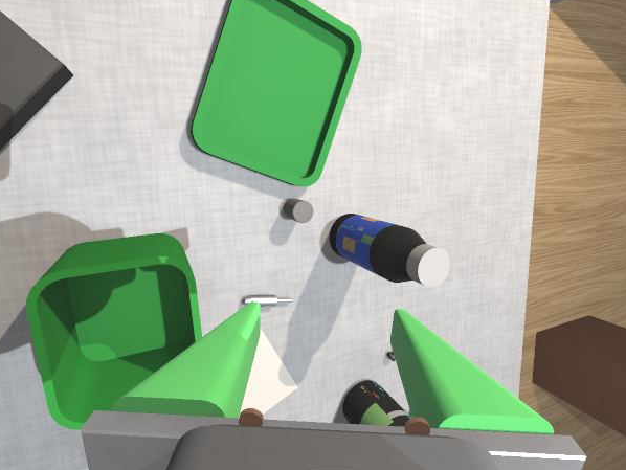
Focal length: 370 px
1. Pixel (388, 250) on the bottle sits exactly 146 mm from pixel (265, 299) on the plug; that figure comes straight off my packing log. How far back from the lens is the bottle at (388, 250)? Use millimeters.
326 millimetres
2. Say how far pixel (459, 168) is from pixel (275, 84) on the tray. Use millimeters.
263 millimetres
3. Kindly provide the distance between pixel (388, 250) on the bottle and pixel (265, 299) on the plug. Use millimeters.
146 millimetres
